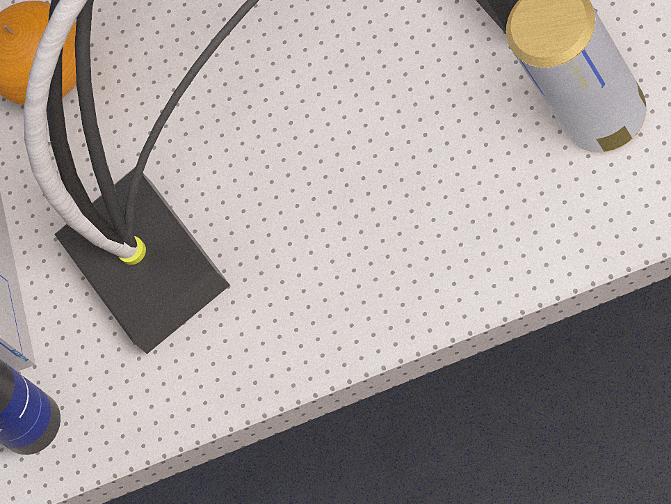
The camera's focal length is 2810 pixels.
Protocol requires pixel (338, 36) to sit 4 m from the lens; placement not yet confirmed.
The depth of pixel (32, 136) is 1.7 m.
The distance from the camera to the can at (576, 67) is 1.6 m.
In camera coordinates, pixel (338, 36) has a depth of 1.8 m.
